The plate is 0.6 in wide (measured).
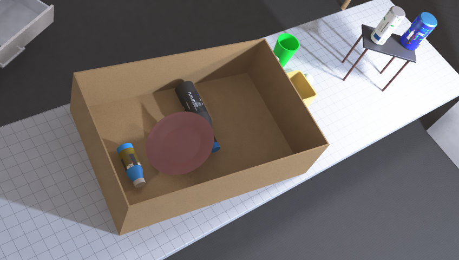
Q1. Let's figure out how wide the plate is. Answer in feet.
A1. It looks closer to 0.6 feet, so I'd double-check that 0.6 in.

